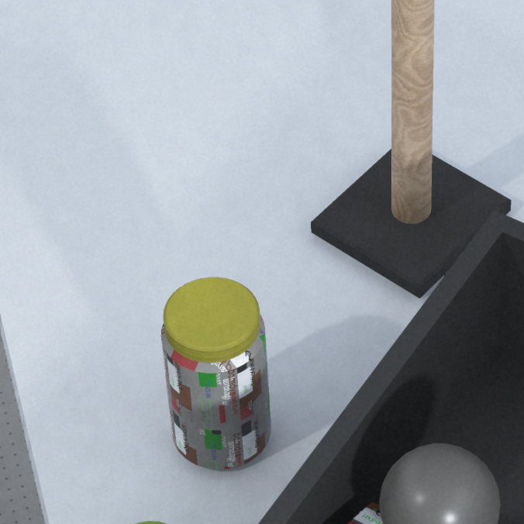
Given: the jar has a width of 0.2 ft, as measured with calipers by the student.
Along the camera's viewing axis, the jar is 4.8 ft out.
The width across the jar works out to 0.2 ft.
